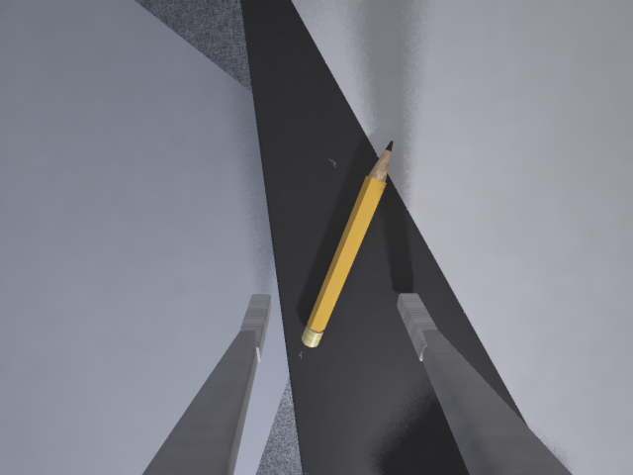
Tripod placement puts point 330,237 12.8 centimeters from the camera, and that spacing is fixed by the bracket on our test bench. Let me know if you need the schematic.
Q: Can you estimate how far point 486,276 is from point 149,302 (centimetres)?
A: Around 30.6 centimeters
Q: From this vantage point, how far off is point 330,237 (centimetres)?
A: 12.8 centimeters
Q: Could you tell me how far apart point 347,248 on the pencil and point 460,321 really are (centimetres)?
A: Around 6.9 centimeters
